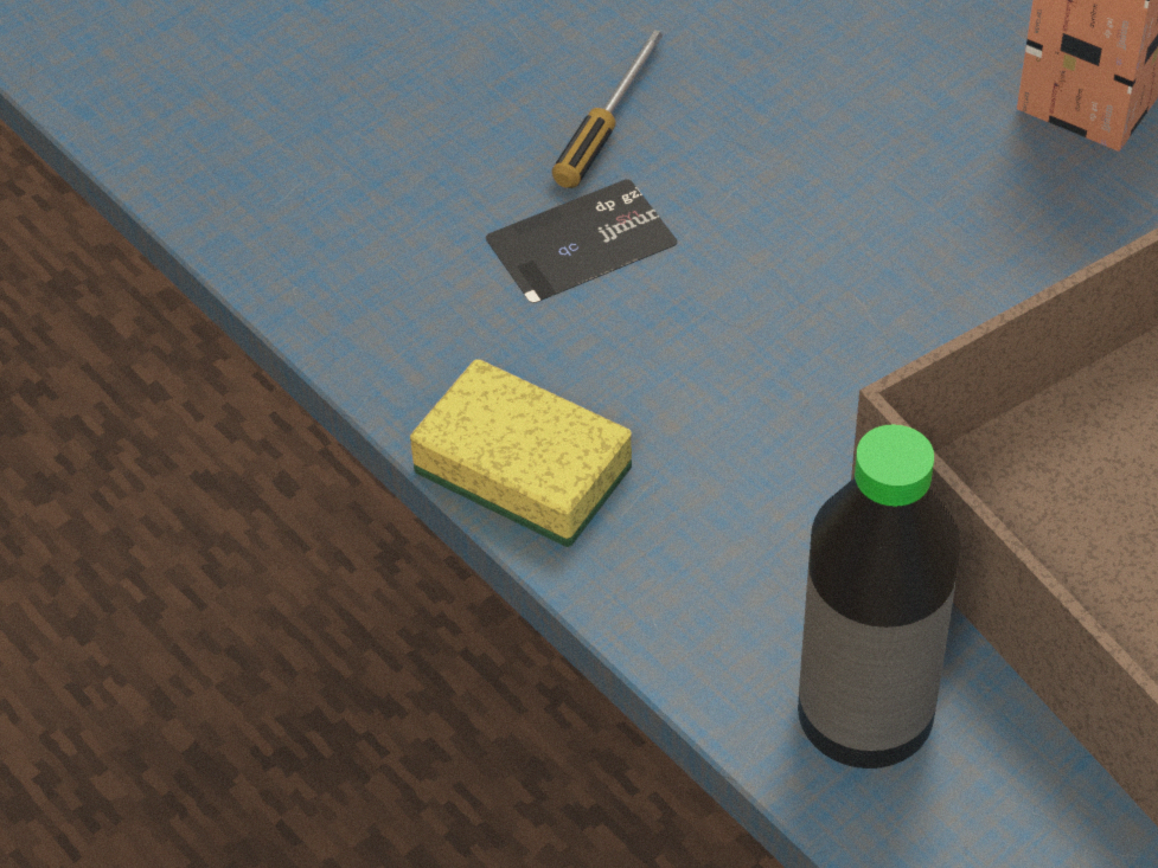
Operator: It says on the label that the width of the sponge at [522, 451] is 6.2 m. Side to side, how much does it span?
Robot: About 6.2 centimetres, going by the photo. Is 6.2 m a typo?
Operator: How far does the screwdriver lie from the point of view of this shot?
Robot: I'd estimate 131.3 centimetres.
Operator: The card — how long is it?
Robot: 8.5 centimetres, roughly.
